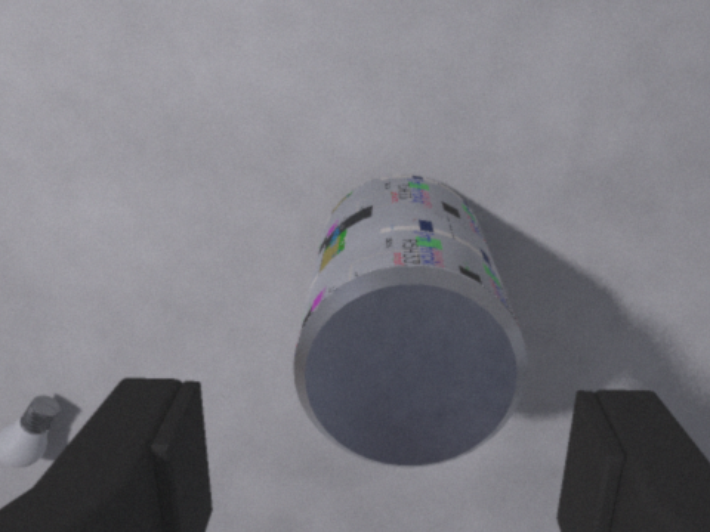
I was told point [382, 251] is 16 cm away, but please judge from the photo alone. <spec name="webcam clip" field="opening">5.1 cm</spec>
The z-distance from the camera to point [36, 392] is 35 cm.
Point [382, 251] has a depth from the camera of 21 cm.
